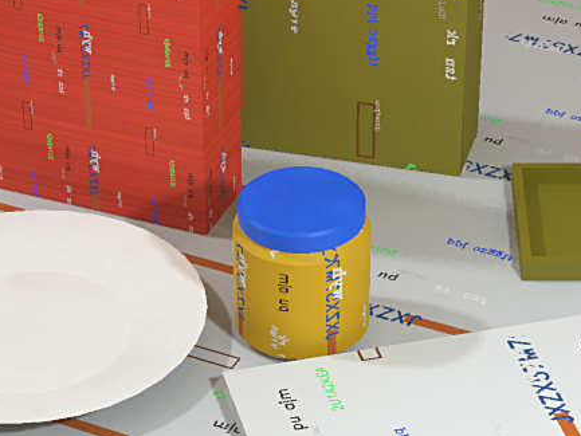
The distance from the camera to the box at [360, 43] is 1.57 m.
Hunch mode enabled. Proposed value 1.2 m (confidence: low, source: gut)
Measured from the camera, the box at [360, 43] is 1.57 m away.
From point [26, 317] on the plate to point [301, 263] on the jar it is 0.2 m.
